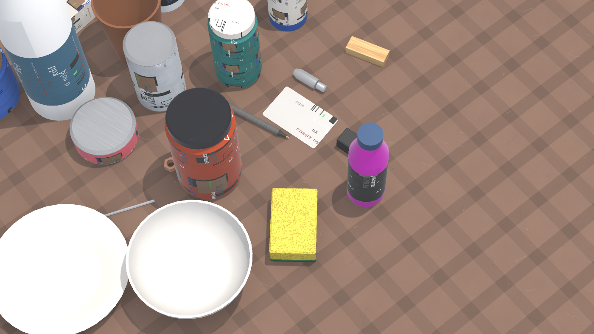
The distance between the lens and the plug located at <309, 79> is 1.46 metres.
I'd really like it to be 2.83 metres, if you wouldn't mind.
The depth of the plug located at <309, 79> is 1.46 metres.
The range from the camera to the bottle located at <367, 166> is 1.29 metres.
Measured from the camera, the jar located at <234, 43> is 1.37 metres away.
